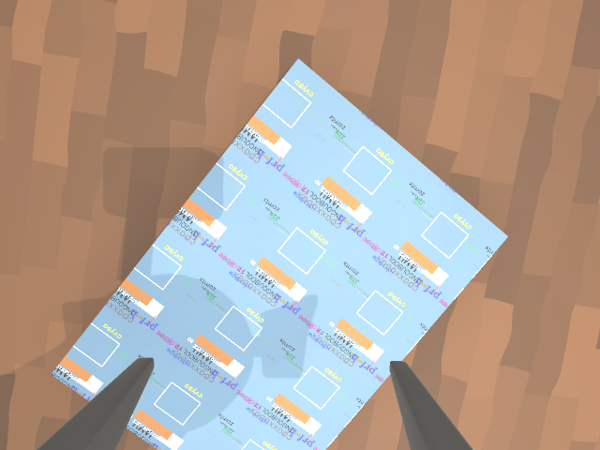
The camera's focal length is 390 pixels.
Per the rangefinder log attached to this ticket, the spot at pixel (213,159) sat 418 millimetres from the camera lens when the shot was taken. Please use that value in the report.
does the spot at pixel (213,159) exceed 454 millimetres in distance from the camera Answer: no
